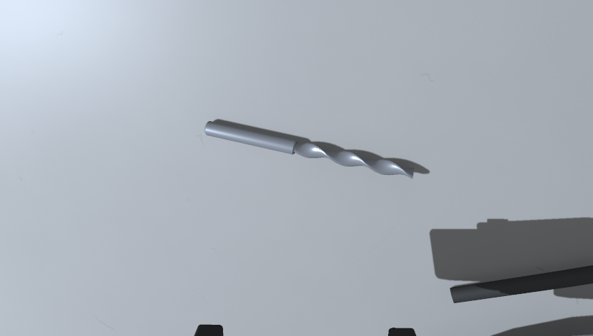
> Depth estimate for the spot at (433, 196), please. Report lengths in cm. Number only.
15
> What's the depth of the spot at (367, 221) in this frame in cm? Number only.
16
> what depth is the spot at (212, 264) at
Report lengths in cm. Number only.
19
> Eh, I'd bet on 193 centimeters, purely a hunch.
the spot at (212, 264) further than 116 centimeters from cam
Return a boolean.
false
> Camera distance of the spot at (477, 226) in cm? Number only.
15
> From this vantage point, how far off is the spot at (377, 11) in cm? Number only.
13
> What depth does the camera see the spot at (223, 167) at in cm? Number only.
17
